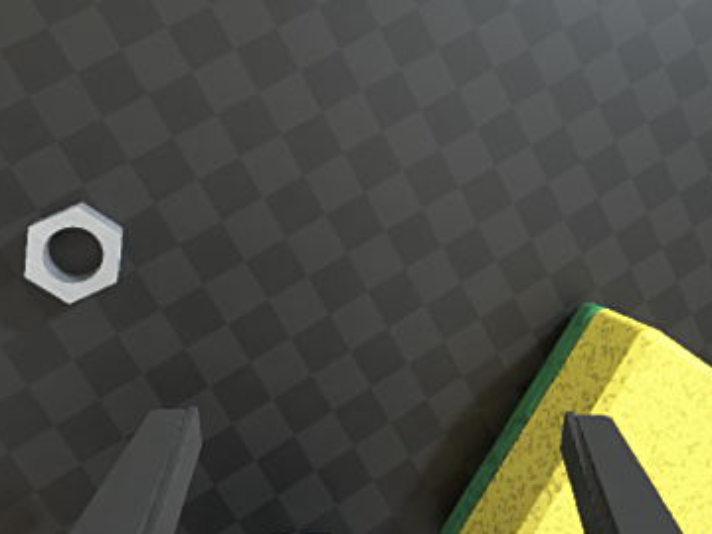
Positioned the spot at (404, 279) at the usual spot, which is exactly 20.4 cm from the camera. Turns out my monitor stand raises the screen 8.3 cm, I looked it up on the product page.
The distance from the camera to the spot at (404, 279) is 20.4 cm.
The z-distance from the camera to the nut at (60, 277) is 17.8 cm.
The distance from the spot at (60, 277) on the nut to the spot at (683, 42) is 17.3 cm.
